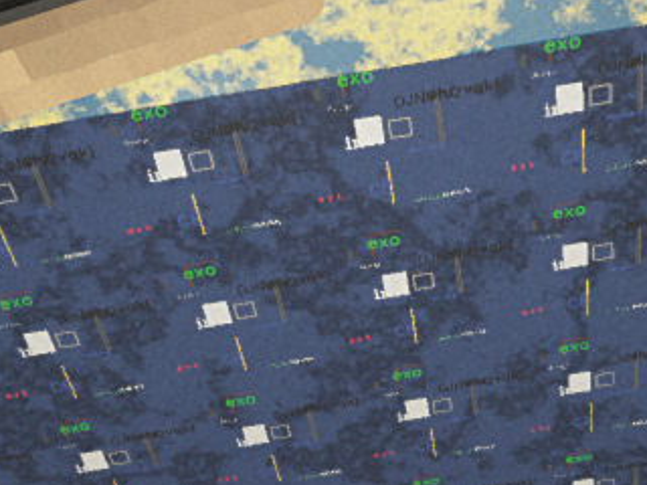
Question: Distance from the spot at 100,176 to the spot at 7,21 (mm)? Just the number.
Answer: 1025

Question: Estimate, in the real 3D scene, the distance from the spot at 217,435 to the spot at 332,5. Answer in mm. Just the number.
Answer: 1452

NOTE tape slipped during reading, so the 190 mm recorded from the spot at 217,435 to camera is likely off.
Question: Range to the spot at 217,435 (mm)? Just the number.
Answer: 1831

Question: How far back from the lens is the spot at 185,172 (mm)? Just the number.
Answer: 1468

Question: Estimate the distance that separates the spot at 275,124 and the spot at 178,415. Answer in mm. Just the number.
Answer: 651

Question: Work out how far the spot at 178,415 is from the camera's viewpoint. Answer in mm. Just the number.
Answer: 1794

